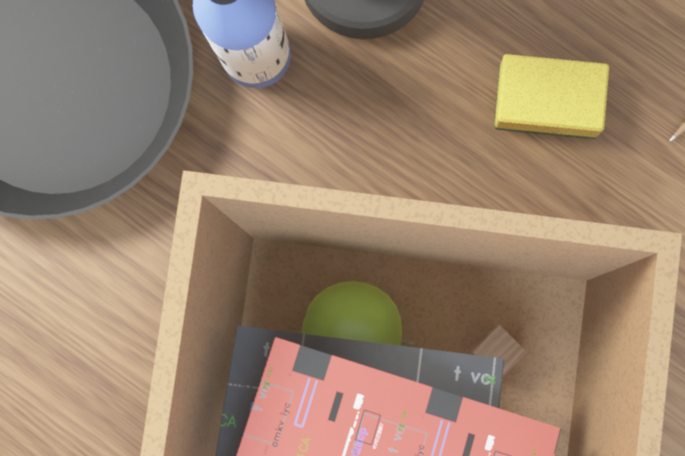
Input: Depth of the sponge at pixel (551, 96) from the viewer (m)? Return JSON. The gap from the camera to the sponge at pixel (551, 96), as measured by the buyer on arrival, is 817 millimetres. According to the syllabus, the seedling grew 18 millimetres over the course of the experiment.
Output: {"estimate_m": 0.817}
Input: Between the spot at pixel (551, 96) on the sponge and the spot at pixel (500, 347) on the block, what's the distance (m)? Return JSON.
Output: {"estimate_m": 0.213}
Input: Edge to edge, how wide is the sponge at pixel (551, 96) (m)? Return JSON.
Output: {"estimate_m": 0.062}
